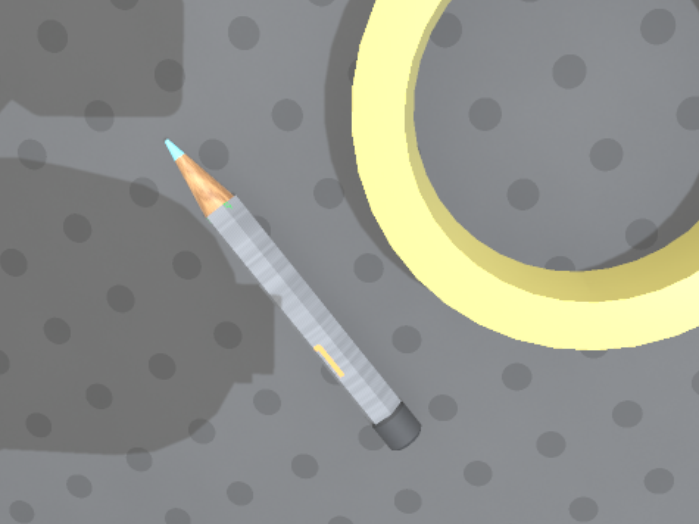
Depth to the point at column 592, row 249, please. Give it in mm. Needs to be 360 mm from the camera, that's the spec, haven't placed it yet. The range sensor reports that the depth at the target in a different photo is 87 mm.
177 millimetres
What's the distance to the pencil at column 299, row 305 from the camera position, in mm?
183 millimetres
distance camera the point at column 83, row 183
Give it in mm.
193 millimetres
